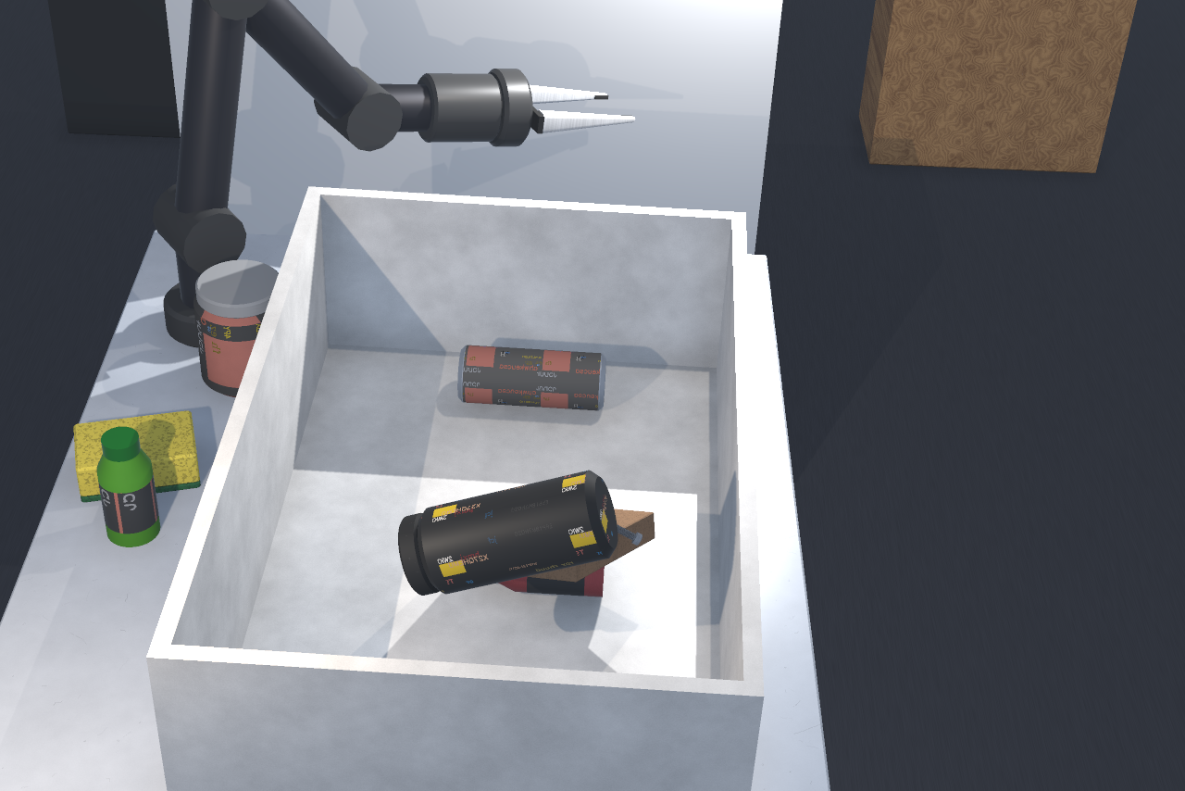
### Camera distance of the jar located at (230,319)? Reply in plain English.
Looks like 1.61m.

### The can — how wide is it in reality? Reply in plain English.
Somewhere near 0.05m.

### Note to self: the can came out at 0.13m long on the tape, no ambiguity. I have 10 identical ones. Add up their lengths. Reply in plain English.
It works out to 1.3m.

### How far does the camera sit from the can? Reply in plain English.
1.59m.

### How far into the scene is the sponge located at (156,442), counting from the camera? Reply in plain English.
1.51m.

